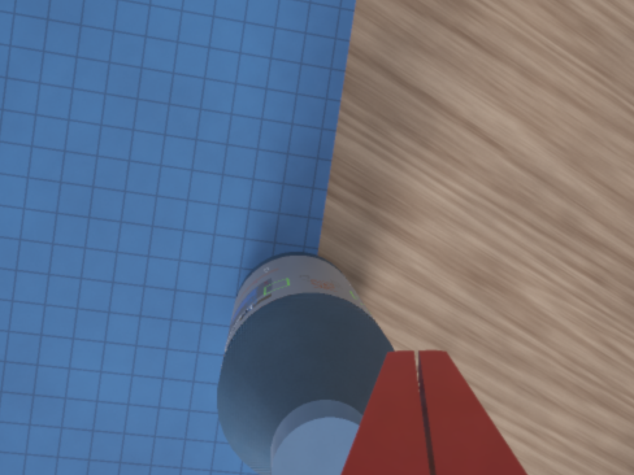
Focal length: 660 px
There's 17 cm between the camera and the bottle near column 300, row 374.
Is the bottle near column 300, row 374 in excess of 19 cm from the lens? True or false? false
